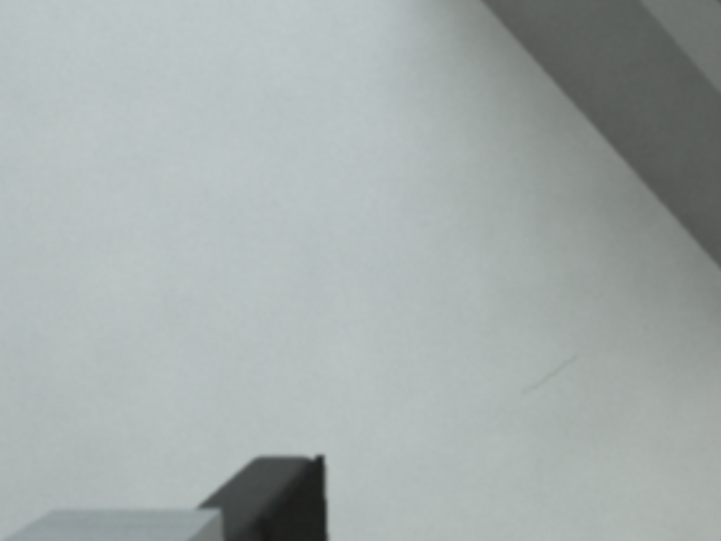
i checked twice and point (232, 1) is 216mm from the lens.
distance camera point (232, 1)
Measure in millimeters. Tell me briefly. The range from the camera to point (232, 1) is 216mm.
